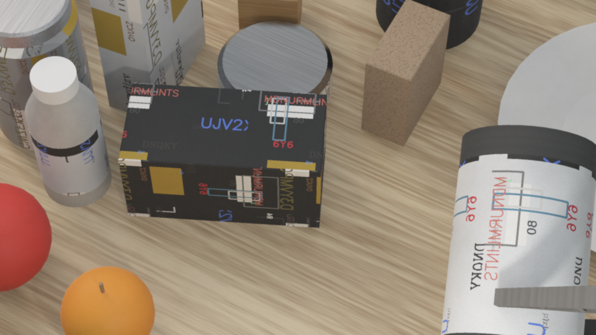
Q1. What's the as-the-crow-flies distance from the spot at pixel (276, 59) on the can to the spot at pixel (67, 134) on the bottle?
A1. 7 inches

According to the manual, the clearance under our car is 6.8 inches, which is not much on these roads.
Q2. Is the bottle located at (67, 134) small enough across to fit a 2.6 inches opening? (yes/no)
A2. Yes

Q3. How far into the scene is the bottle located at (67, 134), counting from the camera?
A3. 34.5 inches

